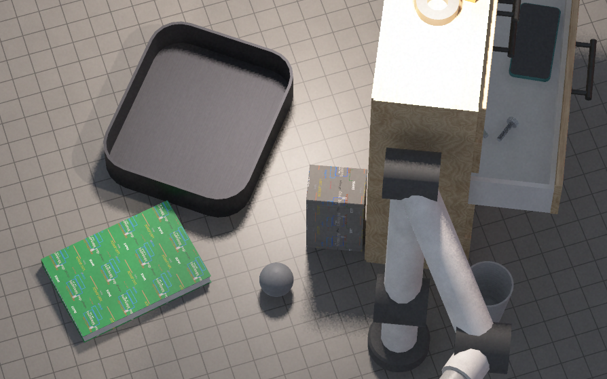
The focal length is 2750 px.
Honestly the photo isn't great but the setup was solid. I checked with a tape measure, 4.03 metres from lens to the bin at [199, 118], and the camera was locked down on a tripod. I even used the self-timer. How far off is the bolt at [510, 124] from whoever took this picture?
3.79 metres

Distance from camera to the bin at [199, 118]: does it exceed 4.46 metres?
no

